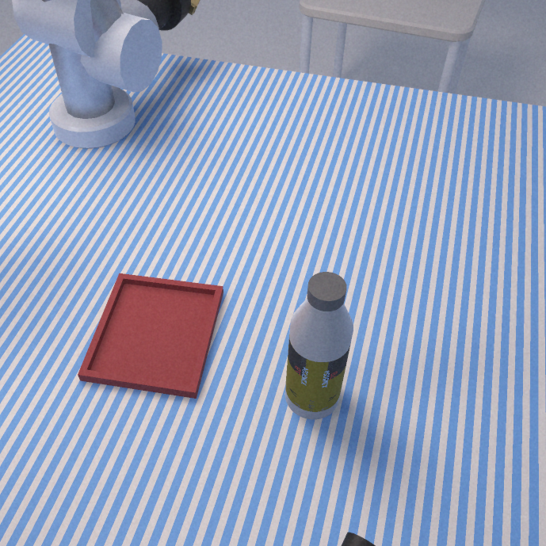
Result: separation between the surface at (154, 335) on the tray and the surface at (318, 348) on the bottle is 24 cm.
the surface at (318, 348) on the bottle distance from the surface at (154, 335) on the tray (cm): 24
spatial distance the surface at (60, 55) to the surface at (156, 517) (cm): 64
